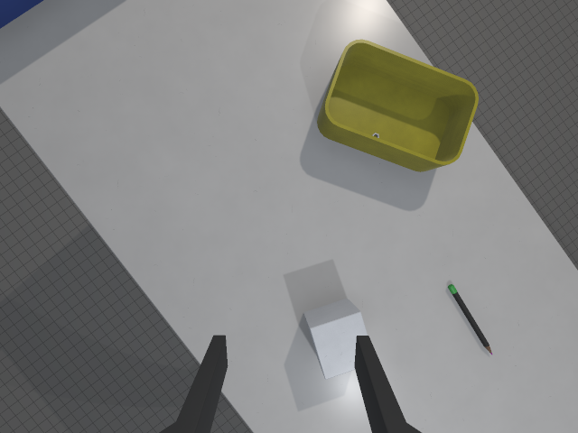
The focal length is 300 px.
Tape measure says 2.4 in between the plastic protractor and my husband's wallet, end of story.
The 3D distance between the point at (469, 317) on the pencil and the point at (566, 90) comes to 60.7 in.
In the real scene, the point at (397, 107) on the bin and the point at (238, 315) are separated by 15.2 in, point to point.
